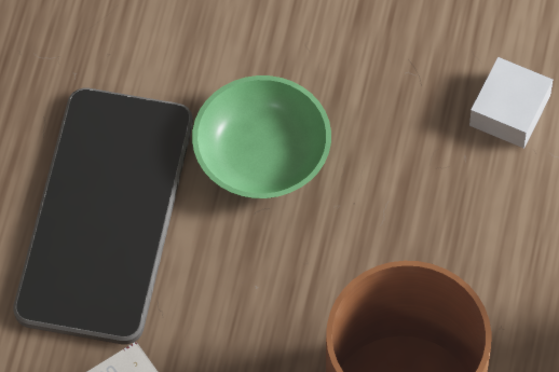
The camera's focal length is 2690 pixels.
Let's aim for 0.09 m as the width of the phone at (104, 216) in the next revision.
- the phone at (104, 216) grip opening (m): 0.07
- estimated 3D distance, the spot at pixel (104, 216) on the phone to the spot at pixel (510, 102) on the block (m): 0.24
